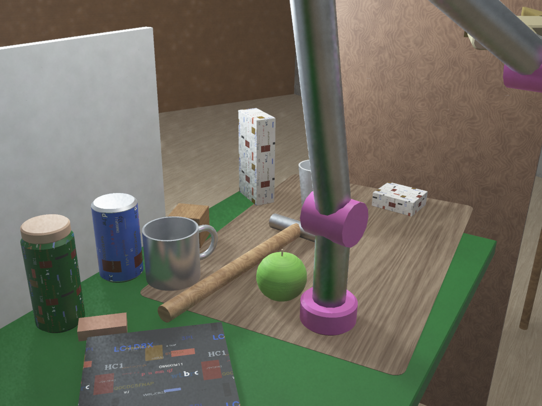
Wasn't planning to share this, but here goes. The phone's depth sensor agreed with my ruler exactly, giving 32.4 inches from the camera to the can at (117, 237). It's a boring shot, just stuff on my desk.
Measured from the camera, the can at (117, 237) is 32.4 inches away.
